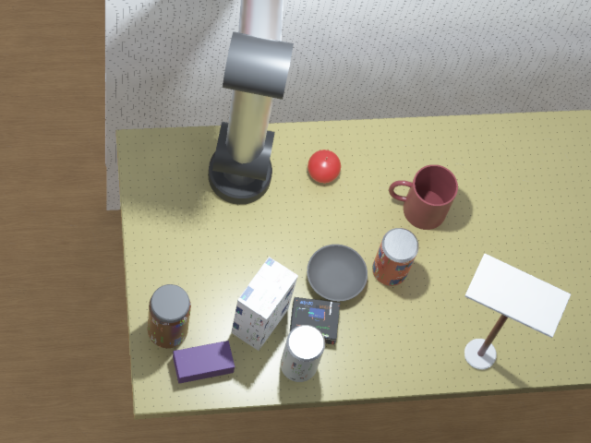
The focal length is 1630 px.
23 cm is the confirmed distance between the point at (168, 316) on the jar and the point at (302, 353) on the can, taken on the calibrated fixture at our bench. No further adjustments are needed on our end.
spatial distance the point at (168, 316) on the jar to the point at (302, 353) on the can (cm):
23
